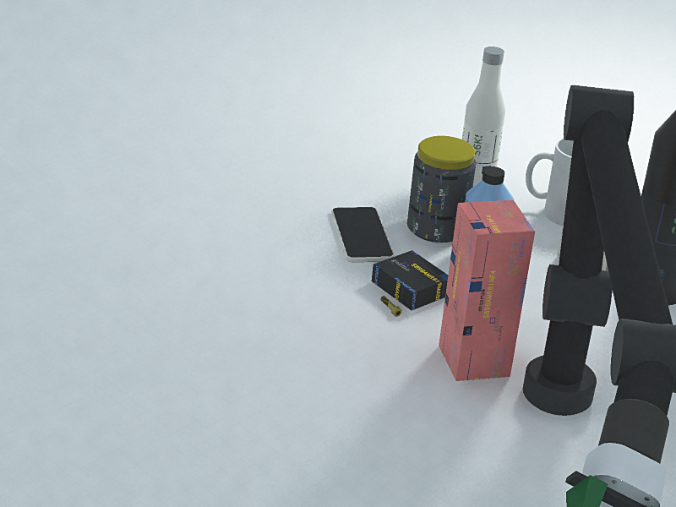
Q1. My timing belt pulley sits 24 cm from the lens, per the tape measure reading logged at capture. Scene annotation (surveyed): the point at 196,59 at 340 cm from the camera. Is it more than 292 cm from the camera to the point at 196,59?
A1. yes

